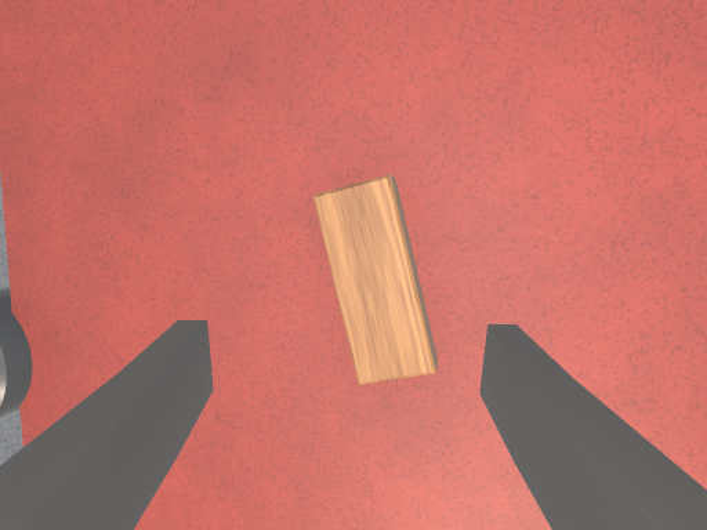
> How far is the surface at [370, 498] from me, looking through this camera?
9.4in
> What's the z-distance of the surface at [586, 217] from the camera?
7.9in
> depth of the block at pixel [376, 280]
8in
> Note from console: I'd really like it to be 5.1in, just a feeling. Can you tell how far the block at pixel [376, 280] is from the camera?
8in
